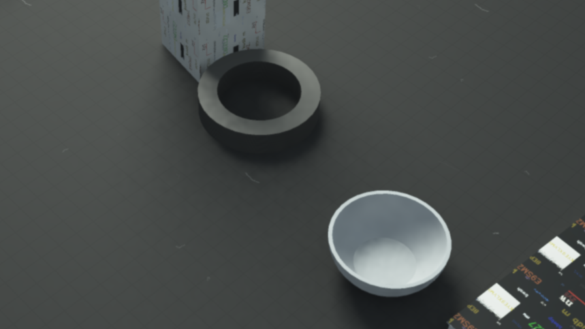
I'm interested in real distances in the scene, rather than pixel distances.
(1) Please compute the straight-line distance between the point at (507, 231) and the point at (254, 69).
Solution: 0.272 m.
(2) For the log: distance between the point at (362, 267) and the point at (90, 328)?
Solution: 0.218 m.
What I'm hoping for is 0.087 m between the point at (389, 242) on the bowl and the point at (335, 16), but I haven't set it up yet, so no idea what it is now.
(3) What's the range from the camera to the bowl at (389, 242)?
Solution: 0.84 m.
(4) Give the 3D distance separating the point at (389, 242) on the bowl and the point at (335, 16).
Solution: 0.286 m.
